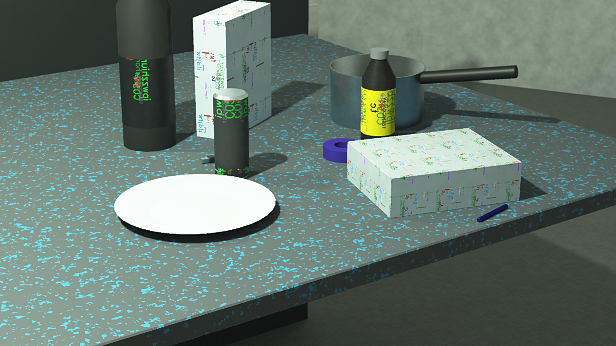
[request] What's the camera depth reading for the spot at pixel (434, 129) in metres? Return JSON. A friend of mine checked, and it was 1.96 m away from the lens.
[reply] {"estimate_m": 1.96}
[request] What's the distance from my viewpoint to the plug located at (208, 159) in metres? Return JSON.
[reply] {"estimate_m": 1.79}
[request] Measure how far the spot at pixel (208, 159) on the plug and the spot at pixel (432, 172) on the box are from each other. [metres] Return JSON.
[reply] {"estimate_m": 0.39}
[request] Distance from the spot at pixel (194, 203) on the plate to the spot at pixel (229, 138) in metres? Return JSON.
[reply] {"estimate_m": 0.13}
